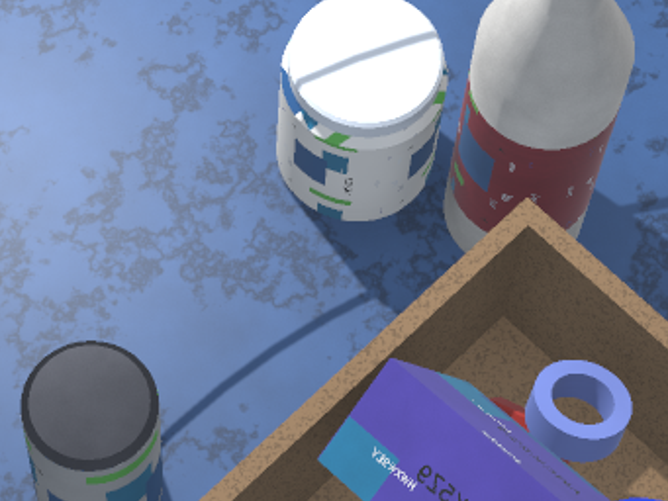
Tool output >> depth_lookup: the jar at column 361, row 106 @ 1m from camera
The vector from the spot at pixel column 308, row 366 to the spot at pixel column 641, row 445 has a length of 0.139m.
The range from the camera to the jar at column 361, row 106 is 1m.
